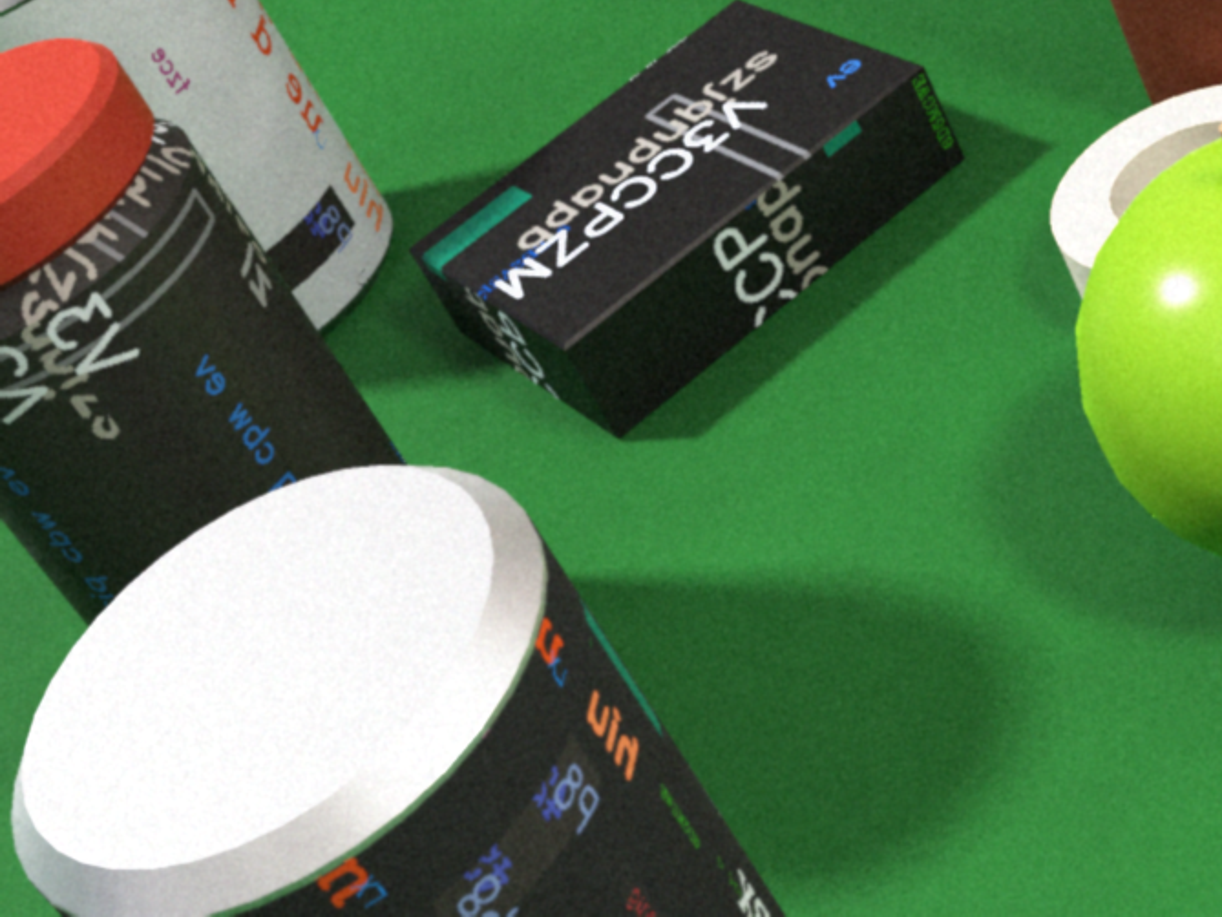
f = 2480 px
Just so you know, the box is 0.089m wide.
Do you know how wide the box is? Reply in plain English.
0.089m wide.

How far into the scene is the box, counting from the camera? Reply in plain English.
0.432m from the camera.

